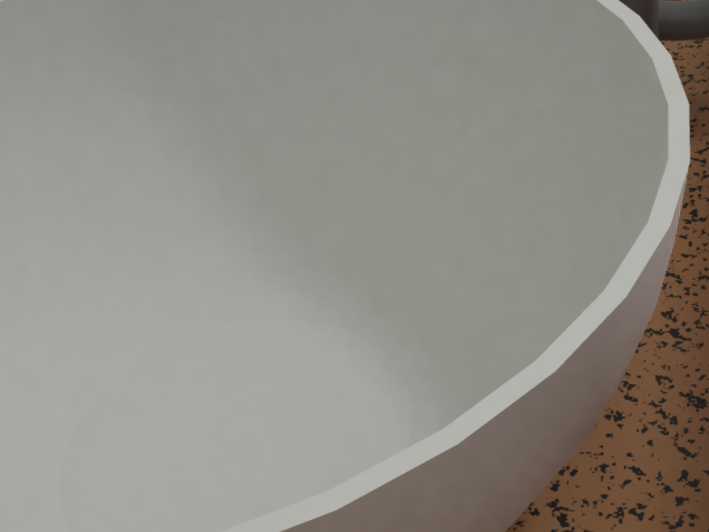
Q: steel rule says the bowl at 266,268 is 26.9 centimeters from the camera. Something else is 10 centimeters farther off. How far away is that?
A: 36.9 centimeters
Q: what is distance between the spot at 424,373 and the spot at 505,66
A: 6.3 centimeters
